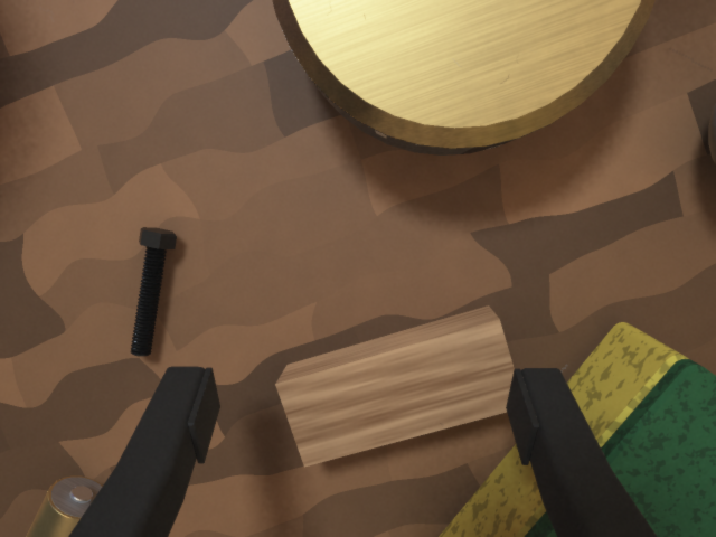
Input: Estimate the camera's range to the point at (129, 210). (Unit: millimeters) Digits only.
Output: 160
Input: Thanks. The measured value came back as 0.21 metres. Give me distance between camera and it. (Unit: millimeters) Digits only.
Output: 210
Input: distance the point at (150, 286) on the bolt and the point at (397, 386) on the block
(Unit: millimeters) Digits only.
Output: 99
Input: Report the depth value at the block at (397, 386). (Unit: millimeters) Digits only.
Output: 191
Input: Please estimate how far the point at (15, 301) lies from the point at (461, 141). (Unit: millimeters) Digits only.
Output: 186
